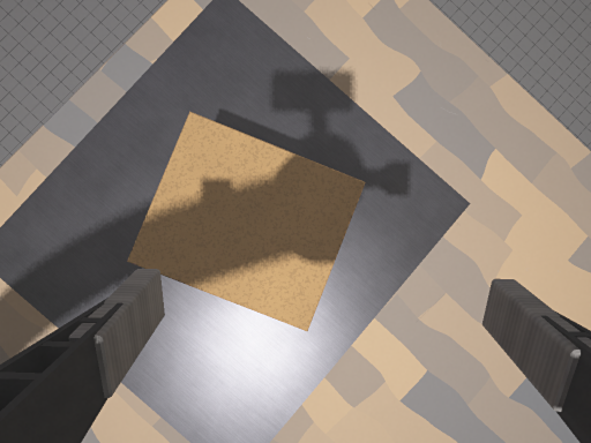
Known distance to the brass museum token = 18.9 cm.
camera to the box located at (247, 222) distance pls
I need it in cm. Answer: 23
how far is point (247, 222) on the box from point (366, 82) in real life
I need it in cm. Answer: 19.3
